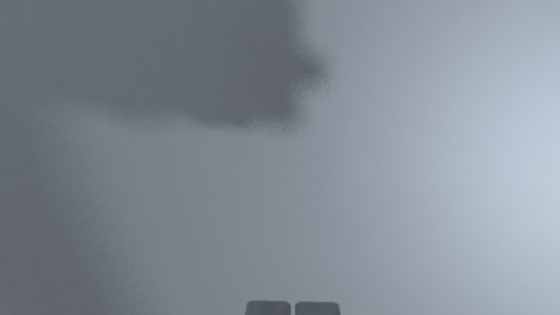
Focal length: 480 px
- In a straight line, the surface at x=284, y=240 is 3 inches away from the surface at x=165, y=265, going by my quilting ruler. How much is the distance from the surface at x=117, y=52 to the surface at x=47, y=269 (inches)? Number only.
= 6
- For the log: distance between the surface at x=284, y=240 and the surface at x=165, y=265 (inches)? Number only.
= 3
